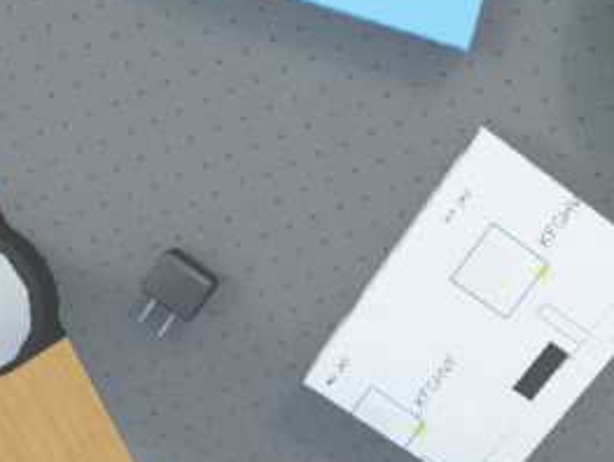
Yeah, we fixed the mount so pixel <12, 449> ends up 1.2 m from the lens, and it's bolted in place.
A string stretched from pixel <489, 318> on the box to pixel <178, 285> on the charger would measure 0.136 m.
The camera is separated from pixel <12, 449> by 1.2 m.
